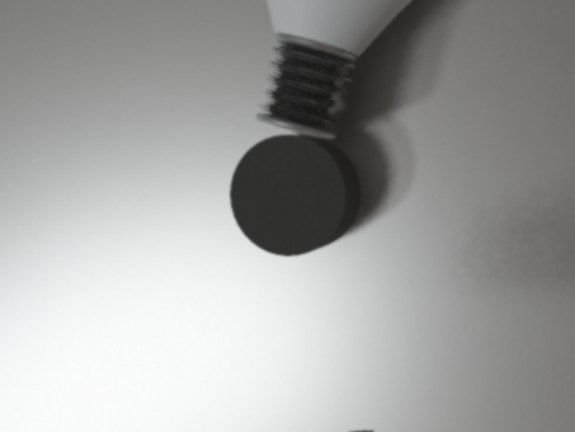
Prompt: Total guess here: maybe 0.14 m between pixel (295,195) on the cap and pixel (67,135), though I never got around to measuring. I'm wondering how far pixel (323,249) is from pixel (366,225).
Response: 0.02 m.

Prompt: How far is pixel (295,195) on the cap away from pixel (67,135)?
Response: 0.1 m.

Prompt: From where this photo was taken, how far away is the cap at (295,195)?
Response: 0.23 m.

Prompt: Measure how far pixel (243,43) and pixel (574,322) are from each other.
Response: 0.14 m.

